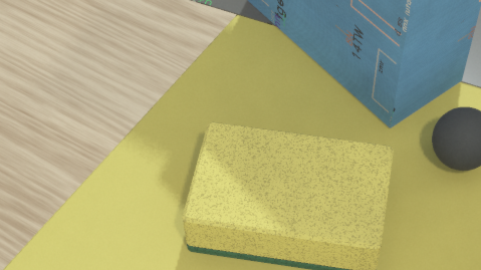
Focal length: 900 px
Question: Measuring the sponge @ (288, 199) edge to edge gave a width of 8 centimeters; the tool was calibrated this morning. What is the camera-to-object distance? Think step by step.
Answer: Real size = 8.0 cm (as stated)
Edge pixels: (277, 264), (295, 133)
Apparent size = sqrt((295 - 277)**2 + (264 - 133)**2) = 132 px
Distance from the camera = focal length * real size / apparent size = 900 * 8.0 / 132 = 54.5 cm
